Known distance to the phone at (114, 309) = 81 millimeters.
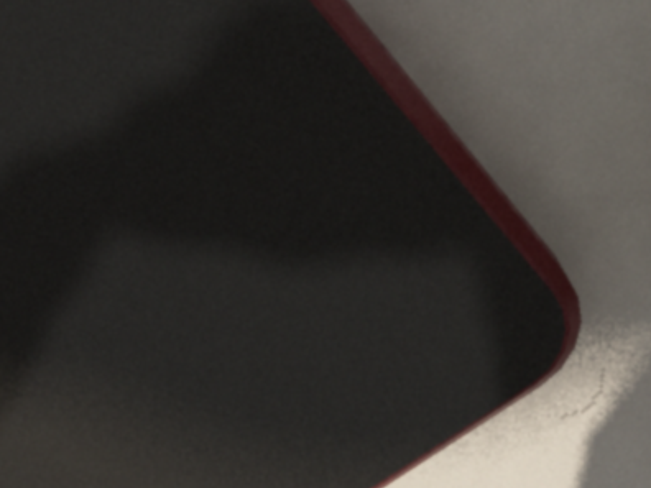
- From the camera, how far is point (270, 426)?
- It's 86 millimeters away.
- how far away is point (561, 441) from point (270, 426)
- 32 millimeters
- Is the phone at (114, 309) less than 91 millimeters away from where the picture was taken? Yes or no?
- yes
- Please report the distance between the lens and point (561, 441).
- It's 95 millimeters away.
